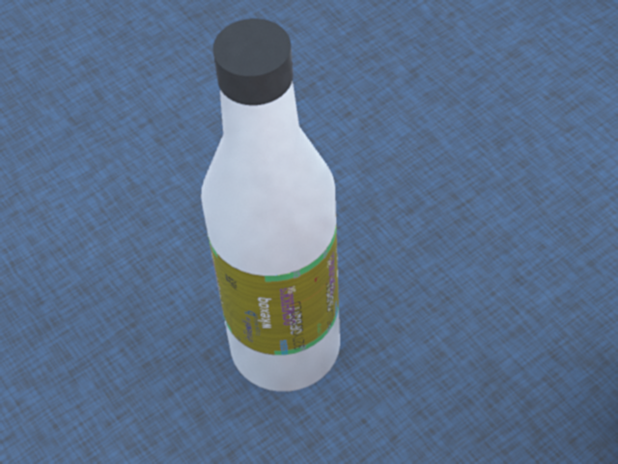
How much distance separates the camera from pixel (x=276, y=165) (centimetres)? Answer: Approx. 48.1 cm.
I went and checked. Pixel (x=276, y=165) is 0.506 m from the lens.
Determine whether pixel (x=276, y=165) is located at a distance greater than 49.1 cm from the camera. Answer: Yes.
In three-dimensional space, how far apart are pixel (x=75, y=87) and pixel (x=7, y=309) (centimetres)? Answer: Approx. 17.4 cm.
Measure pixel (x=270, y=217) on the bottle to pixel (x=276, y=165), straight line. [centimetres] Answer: Approx. 2.7 cm.
